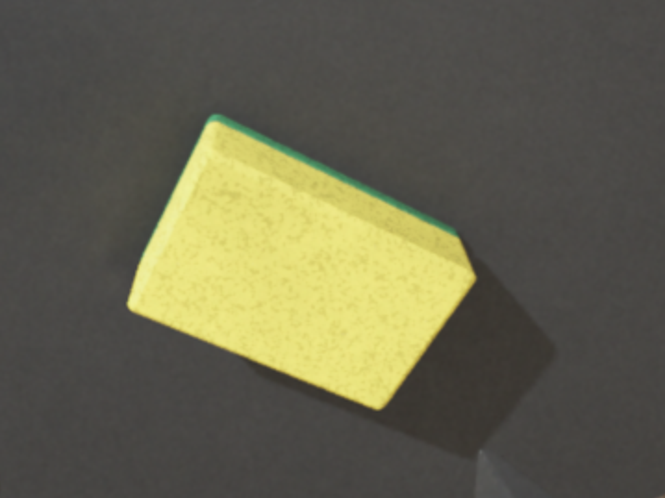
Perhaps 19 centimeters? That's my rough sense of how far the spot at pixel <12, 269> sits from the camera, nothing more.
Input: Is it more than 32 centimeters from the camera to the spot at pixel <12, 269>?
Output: No
